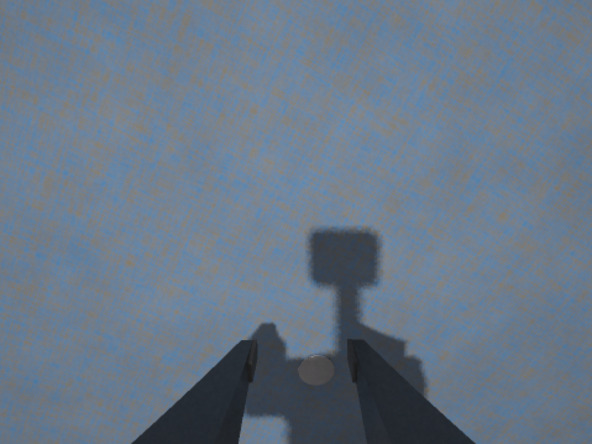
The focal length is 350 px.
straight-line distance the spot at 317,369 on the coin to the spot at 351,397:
3.7 centimetres.
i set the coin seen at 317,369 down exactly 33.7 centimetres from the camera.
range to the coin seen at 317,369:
33.7 centimetres.
